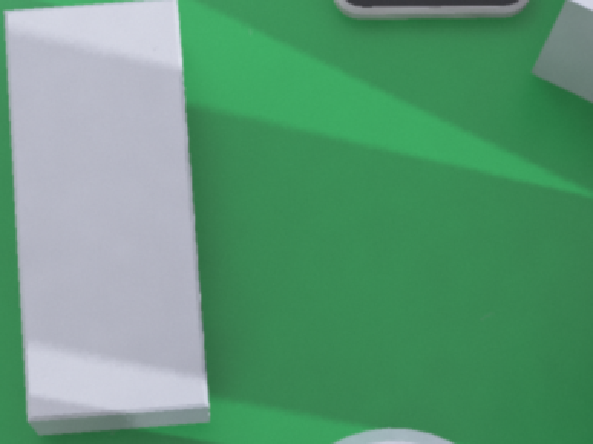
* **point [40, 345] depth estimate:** 23.8in
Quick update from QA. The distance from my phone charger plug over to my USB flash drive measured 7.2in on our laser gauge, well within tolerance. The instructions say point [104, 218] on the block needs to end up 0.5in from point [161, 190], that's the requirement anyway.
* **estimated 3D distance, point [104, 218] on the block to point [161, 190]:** 0.8in
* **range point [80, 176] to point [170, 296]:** 1.9in
